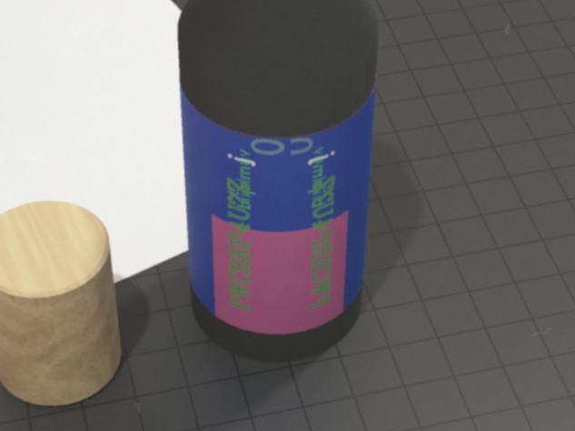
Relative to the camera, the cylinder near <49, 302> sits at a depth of 46.1cm.
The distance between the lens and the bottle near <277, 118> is 43.3cm.
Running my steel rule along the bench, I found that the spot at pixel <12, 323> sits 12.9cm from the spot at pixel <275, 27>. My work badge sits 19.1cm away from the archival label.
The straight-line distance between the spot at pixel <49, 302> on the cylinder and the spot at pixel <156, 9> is 22.1cm.
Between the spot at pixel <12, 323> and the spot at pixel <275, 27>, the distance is 12.9cm.
